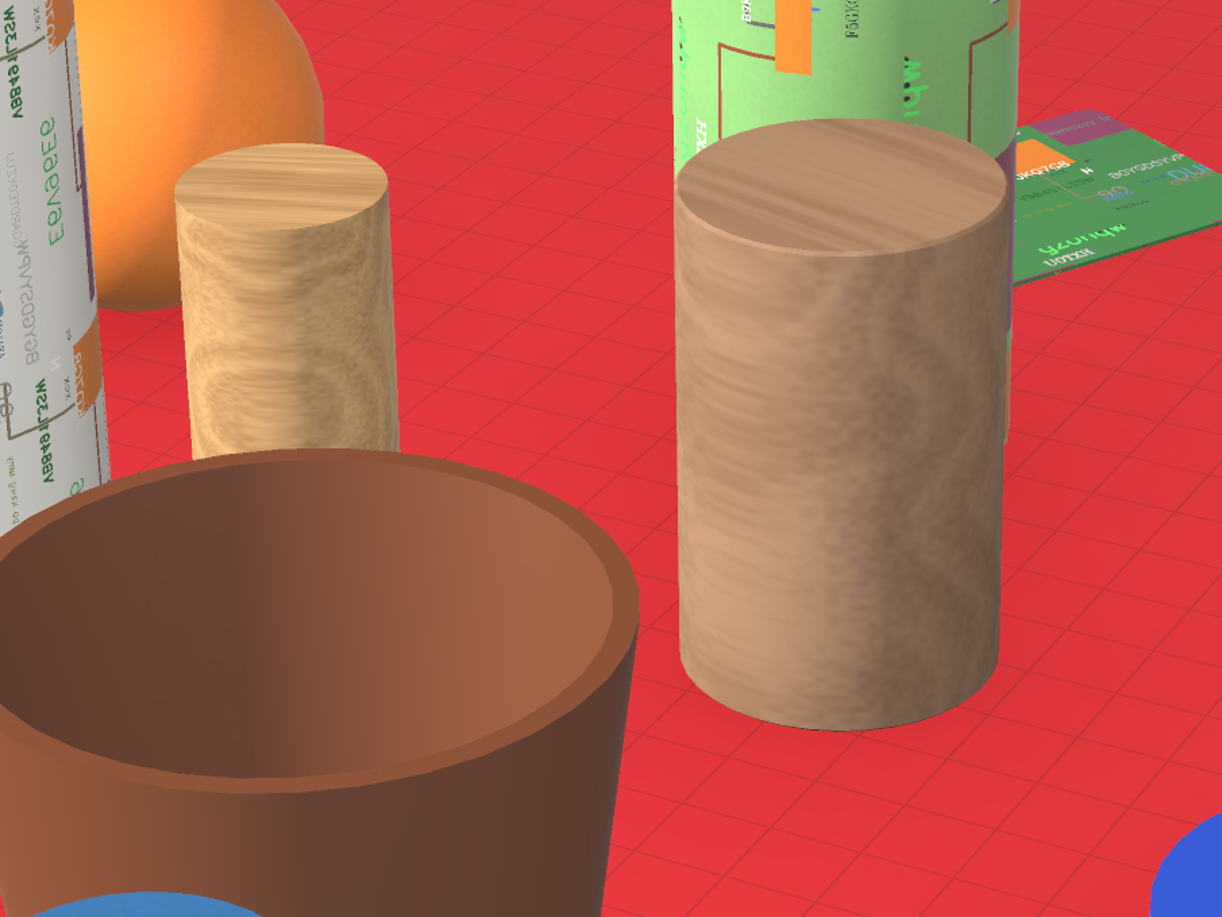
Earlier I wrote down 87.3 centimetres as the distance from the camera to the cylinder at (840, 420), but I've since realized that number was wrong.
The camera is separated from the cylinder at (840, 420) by 62 centimetres.
